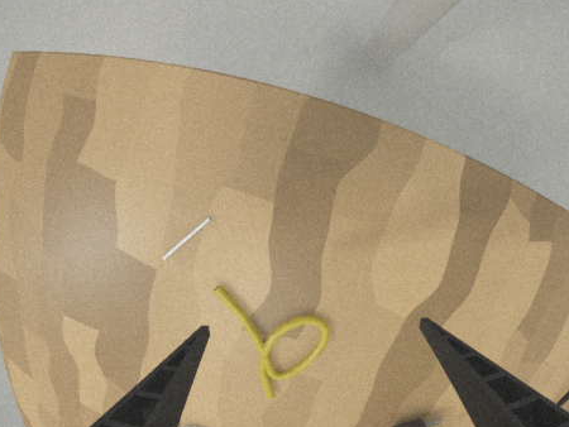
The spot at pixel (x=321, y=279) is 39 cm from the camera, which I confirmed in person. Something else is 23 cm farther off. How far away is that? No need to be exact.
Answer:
62 cm.
